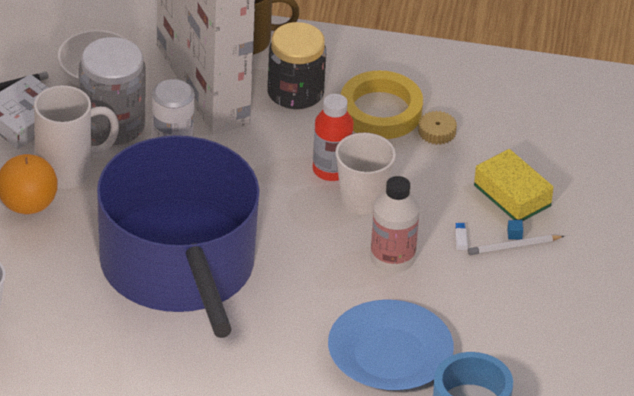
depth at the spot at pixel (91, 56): 4.7 m
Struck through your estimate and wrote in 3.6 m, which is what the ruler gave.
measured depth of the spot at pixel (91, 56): 3.6 m
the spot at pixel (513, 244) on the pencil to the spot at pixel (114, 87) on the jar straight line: 0.4 m
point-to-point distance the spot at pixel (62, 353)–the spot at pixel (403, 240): 0.3 m
